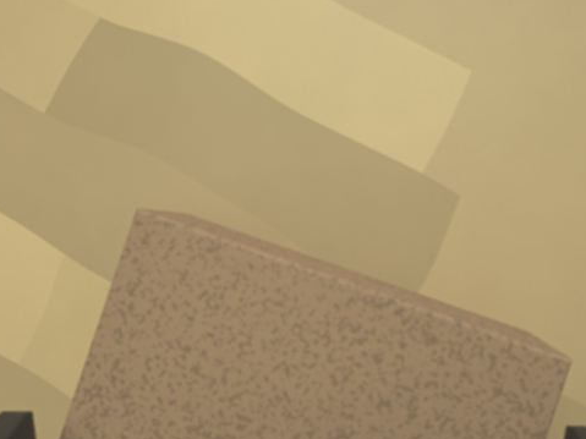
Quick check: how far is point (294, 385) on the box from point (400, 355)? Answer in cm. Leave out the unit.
2.4
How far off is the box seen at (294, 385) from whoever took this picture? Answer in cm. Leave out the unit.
12.7
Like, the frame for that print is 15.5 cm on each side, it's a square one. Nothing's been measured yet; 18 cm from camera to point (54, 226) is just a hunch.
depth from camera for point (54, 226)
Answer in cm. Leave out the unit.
17.5
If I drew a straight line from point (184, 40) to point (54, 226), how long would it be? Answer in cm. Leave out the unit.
6.6
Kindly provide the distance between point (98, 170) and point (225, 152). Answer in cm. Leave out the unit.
3.8
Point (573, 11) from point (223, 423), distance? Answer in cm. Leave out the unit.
13.8
